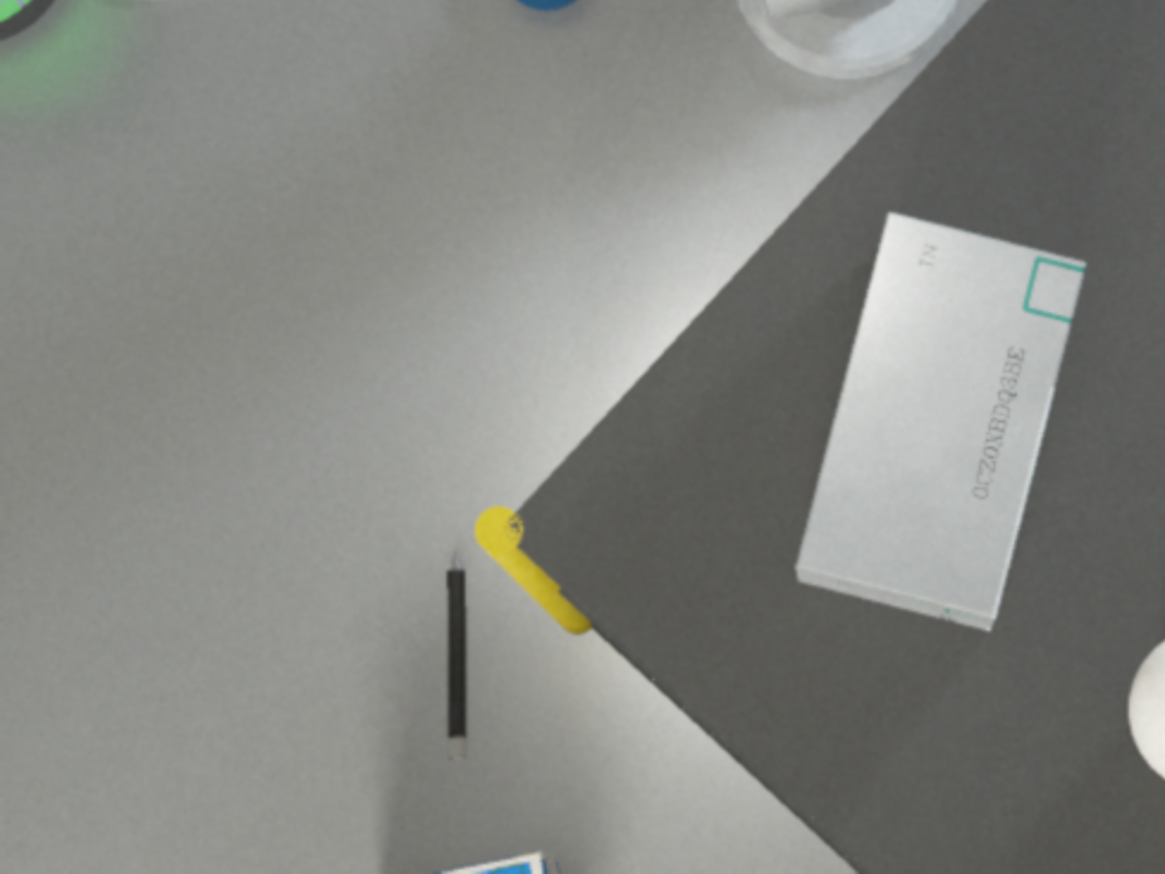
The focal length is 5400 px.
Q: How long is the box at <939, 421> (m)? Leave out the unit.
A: 0.13
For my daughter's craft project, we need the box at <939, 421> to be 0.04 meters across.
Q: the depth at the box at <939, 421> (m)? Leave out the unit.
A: 1.81
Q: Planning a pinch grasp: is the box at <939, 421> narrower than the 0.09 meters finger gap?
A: Yes
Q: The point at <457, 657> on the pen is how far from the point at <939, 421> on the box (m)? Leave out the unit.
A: 0.64
